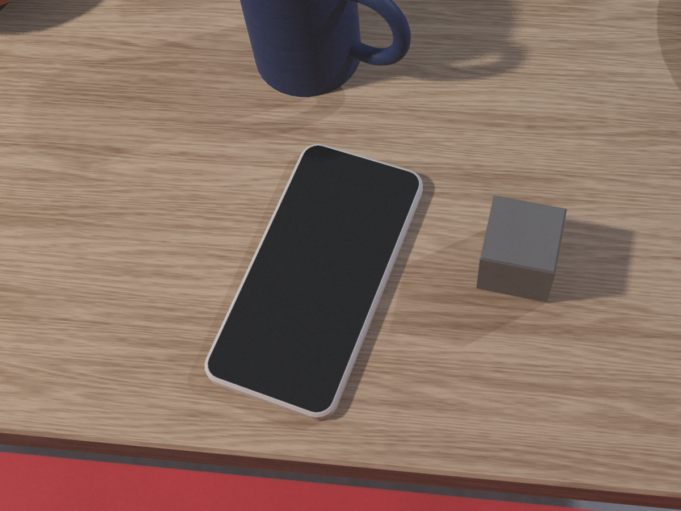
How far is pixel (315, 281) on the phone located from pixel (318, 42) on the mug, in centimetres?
13.2 centimetres
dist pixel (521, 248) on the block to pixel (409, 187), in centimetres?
8.2 centimetres
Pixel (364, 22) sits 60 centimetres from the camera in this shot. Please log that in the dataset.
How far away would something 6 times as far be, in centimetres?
360 centimetres
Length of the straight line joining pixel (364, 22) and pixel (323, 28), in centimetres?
7.8 centimetres
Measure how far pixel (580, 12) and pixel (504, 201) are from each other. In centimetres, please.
16.3 centimetres
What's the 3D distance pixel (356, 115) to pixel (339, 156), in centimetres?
3.5 centimetres
